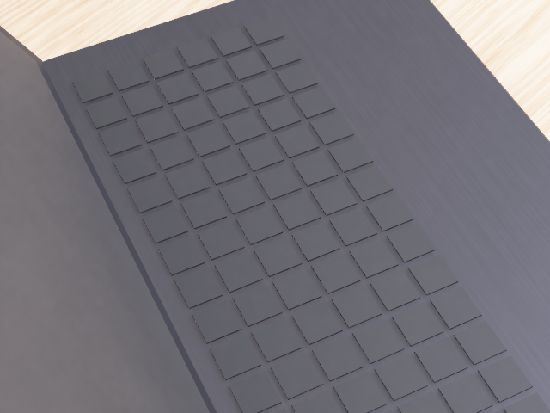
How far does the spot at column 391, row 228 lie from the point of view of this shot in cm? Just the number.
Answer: 49.1
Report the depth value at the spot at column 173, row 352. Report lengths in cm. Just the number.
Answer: 43.3
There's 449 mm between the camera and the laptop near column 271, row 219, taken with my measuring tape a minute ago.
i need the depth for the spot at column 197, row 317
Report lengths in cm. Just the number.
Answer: 42
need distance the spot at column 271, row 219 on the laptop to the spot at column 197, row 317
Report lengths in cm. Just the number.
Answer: 5.5
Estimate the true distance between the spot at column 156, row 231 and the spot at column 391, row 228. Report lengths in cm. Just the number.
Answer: 9.6
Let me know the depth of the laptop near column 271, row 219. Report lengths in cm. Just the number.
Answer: 44.9
